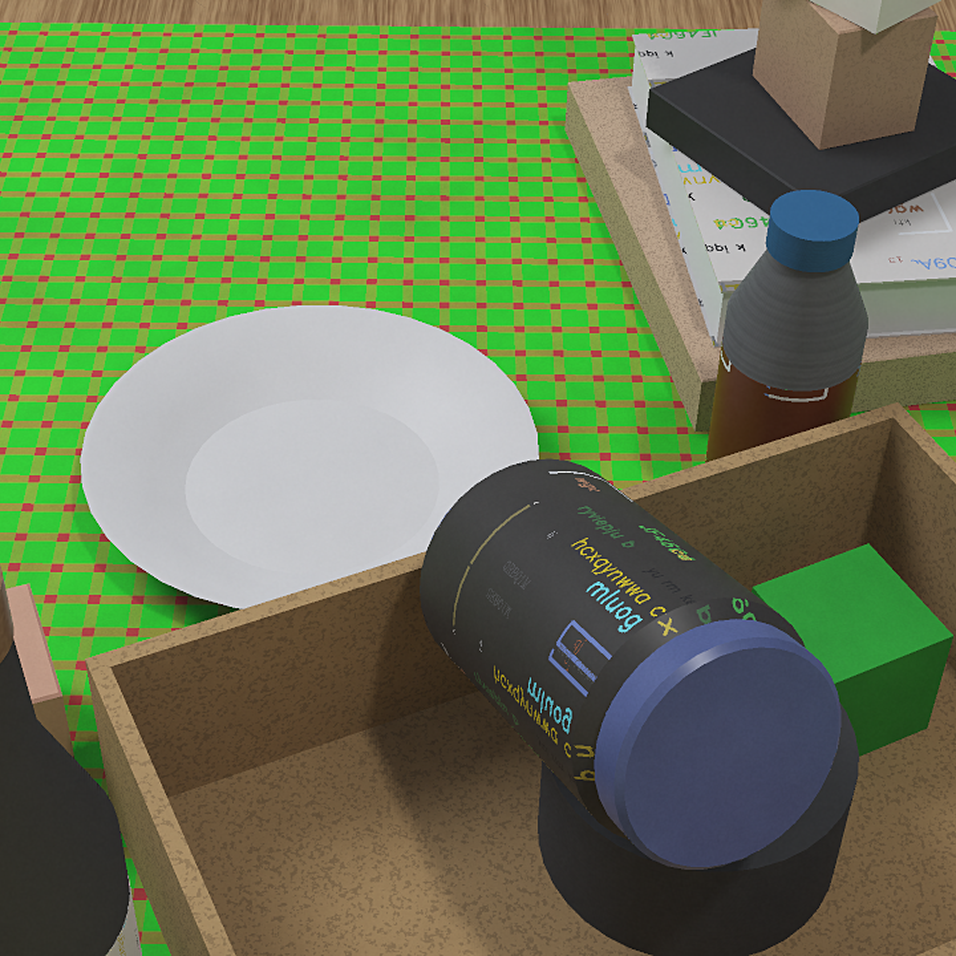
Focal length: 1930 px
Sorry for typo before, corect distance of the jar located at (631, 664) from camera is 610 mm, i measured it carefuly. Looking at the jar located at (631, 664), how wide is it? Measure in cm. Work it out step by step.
Distance ≈ 61.0 cm (given)
Endpoints: (535, 752), (719, 568)
Size in pixels = √((719 - 535)² + (752 - 568)²) = 260 px
True size = distance × size in pixels / focal length = 61.0 × 260 / 1930 = 8.2 cm
